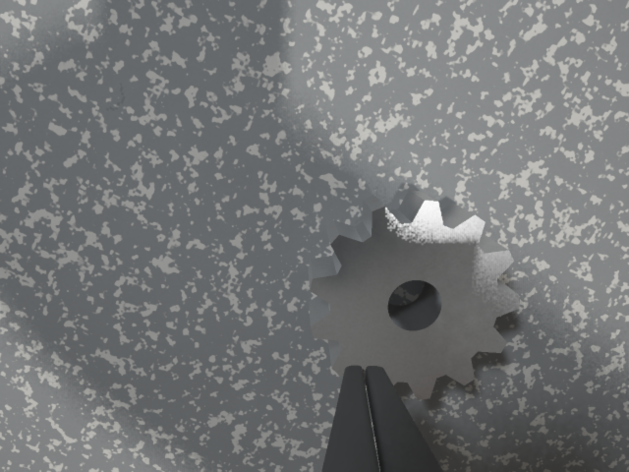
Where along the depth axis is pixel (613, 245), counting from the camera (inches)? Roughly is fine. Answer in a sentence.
Relative to the camera, pixel (613, 245) sits at a depth of 6 in.
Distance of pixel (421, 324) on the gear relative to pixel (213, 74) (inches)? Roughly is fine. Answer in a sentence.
The direct distance between pixel (421, 324) on the gear and pixel (213, 74) works out to 3 in.
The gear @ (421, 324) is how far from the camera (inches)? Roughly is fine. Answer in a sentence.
The gear @ (421, 324) sits 5 in from the camera.
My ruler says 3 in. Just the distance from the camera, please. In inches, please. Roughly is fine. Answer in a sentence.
The camera sees the gear @ (421, 324) at a depth of 3 in.
